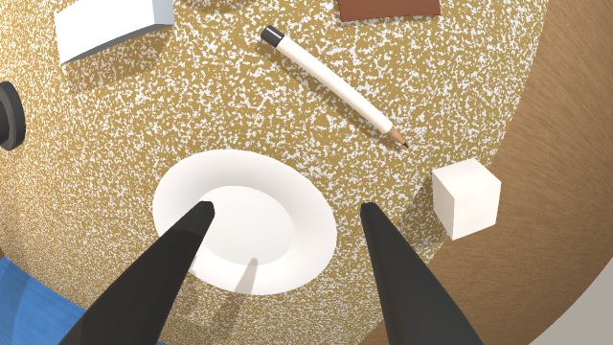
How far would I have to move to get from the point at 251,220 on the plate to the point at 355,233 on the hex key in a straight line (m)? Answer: They're about 0.099 m apart.
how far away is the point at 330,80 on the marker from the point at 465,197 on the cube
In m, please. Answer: About 0.133 m, straight-line.
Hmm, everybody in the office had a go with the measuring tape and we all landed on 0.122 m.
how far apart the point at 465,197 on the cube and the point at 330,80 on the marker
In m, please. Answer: Using the given value, 0.122 m.
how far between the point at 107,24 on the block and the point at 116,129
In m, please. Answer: It comes to 0.092 m.
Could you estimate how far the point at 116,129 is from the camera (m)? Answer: The depth is 0.179 m.
